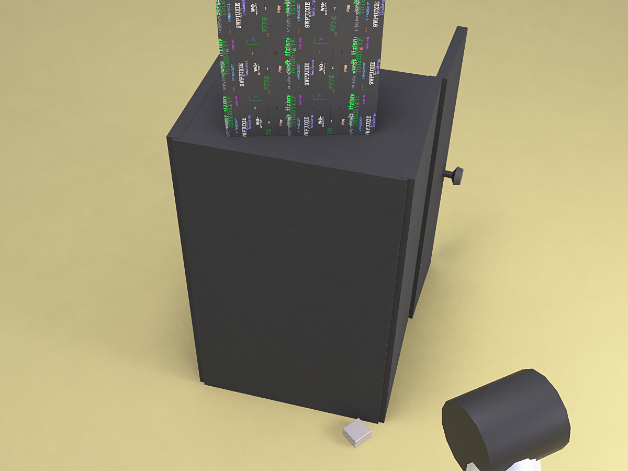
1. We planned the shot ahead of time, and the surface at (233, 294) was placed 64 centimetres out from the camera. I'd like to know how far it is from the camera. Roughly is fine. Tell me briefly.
64 centimetres from the camera.
